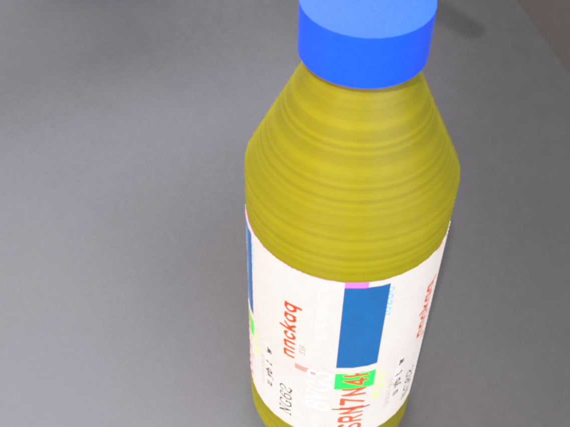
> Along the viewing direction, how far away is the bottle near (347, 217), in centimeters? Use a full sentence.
Seen from the camera, the bottle near (347, 217) lies at a depth of 19.2 centimetres.
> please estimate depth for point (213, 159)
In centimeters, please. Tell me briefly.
Measured from the camera, point (213, 159) is 37.5 centimetres away.
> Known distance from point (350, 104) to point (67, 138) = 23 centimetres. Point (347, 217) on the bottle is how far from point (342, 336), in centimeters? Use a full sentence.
The segment joining point (347, 217) on the bottle and point (342, 336) has a length of 4.4 centimetres.
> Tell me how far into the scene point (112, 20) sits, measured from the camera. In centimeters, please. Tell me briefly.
Point (112, 20) sits 44.4 centimetres from the camera.
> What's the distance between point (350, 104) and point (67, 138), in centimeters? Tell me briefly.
The straight-line distance between point (350, 104) and point (67, 138) is 23 centimetres.
